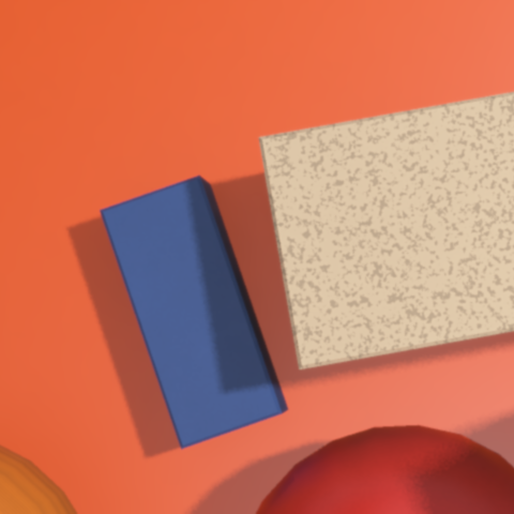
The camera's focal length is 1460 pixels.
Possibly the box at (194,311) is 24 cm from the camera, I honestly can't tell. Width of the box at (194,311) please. 2.7 cm
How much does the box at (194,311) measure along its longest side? 6 cm
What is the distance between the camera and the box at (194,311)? 34.4 cm
